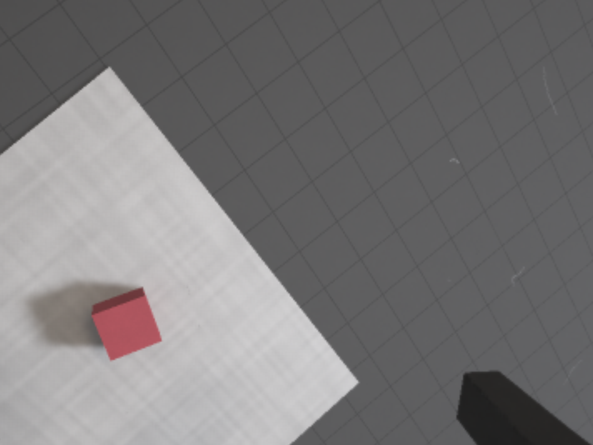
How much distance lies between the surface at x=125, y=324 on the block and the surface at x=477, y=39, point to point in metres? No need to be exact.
about 0.23 m
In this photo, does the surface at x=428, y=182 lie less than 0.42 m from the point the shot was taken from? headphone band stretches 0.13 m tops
yes
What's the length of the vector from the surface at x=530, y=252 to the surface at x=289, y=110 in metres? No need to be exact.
about 0.17 m
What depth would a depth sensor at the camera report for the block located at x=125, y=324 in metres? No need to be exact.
about 0.19 m
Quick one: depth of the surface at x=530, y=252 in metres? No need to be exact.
about 0.3 m
